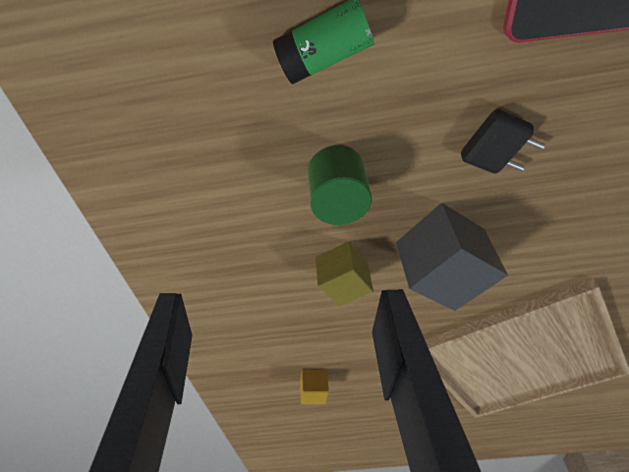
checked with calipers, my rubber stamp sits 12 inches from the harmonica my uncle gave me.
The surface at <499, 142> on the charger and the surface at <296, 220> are 6 inches apart.
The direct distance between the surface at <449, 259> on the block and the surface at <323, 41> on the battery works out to 6.7 inches.
